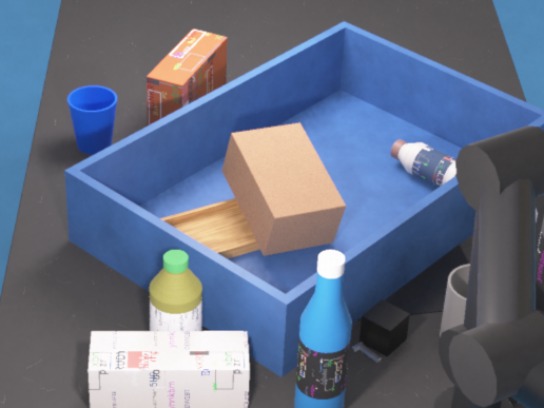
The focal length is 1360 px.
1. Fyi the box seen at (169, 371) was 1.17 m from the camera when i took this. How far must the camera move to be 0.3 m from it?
That comes to 0.87 m.
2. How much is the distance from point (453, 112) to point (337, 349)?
0.48 m
